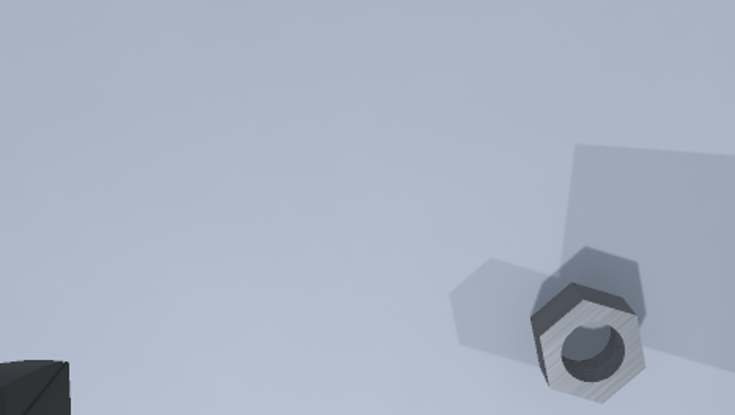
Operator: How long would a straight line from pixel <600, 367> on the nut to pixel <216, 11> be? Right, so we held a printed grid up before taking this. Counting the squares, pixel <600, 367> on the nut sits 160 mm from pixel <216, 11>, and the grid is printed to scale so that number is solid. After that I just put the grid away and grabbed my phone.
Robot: It comes to 160 mm.
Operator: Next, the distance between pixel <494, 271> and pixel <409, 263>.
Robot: Straight line: 27 mm.
